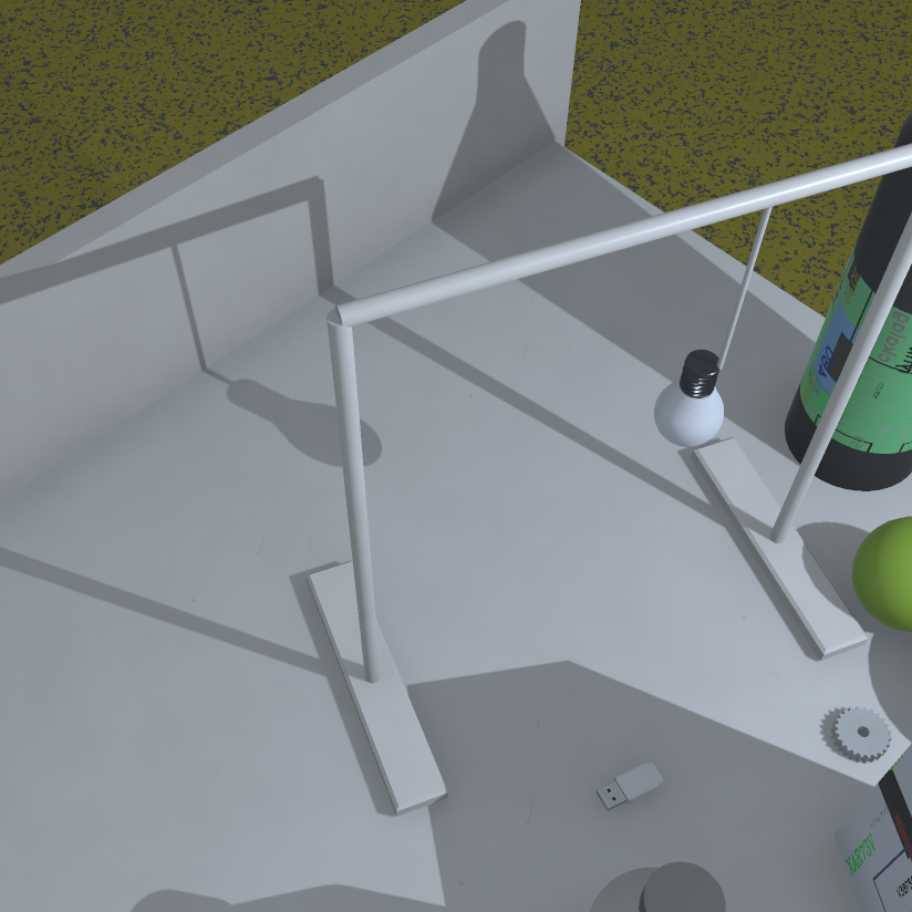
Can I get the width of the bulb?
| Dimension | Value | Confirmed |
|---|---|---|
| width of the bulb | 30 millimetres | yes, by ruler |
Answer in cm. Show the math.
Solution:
Physical span = 3.0 cm (given)
Answer: 3.0 cm
